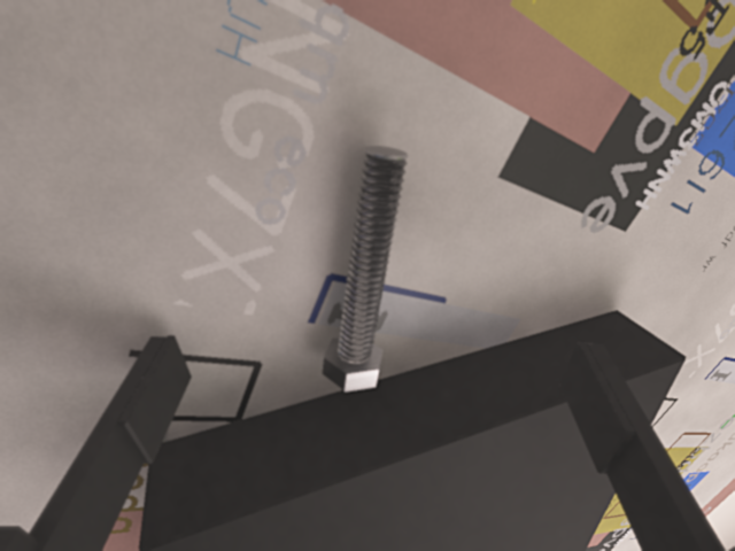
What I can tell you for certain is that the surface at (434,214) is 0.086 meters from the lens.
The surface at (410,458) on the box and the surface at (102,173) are 0.078 meters apart.
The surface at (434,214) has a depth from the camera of 0.086 meters.
